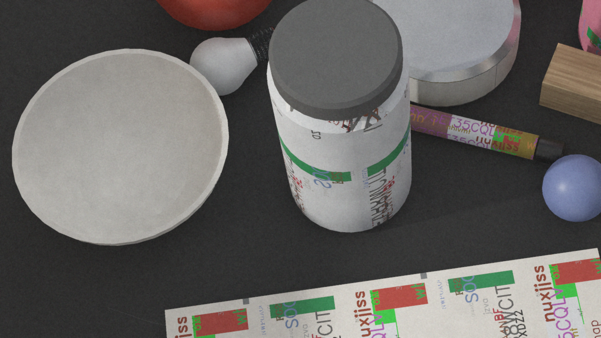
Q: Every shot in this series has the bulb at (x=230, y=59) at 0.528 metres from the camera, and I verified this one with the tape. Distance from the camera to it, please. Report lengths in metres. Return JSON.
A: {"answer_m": 0.528}
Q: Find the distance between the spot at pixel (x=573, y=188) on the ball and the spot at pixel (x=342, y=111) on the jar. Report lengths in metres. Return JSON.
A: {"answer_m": 0.109}
